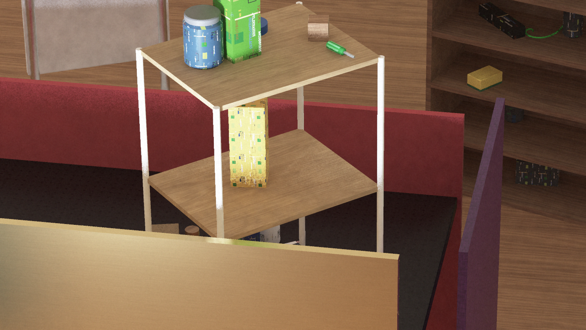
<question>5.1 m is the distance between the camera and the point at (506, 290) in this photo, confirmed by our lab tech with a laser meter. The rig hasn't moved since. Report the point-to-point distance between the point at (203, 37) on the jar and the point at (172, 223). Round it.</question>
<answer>0.6 m</answer>
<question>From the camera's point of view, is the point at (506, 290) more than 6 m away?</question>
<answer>no</answer>
